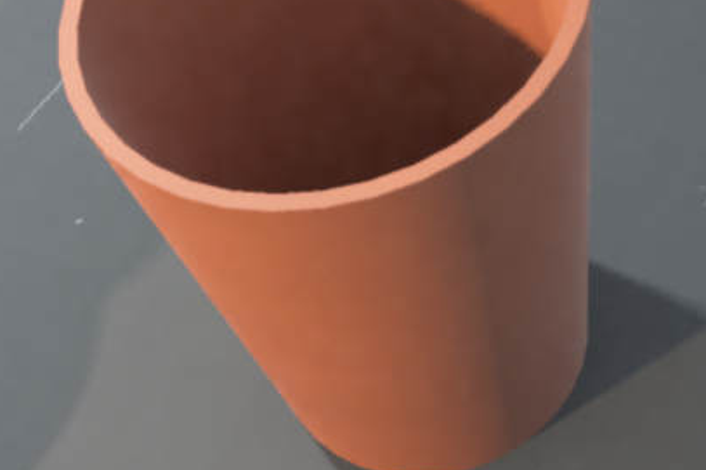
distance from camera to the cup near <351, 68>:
393 millimetres
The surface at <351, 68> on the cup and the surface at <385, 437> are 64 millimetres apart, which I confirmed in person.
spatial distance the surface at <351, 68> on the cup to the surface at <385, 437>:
64 millimetres
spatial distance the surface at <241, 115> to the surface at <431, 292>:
65 millimetres
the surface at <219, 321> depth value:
388 millimetres
